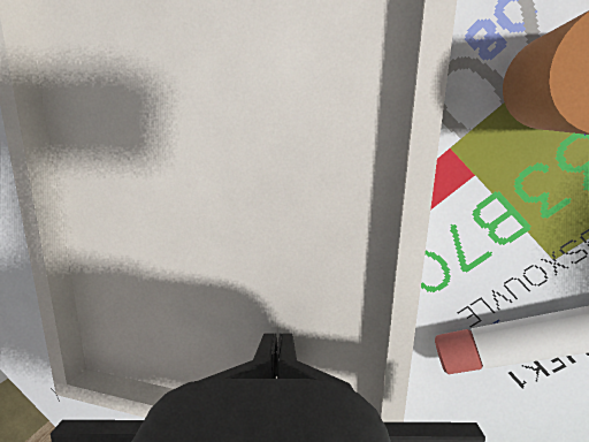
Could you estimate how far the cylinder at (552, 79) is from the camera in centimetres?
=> about 8 cm
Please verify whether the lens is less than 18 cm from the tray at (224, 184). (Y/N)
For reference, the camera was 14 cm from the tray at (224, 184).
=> Y
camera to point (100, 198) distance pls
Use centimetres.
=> about 16 cm
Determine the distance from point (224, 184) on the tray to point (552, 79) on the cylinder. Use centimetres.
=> about 10 cm
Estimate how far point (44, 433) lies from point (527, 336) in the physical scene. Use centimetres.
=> about 183 cm
